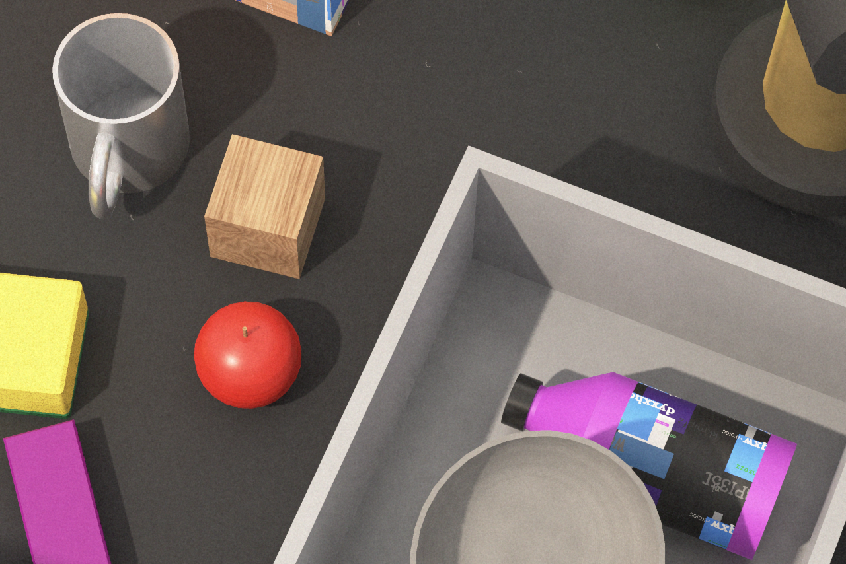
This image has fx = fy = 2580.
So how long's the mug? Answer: 0.4 feet
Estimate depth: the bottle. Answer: 4.6 feet
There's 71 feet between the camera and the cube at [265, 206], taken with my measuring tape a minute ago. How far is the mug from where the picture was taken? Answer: 5.1 feet
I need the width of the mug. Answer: 0.2 feet
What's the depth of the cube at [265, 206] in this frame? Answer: About 4.8 feet, going by the photo. Is 71 feet a typo?
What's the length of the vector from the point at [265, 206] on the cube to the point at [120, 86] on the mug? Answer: 0.5 feet
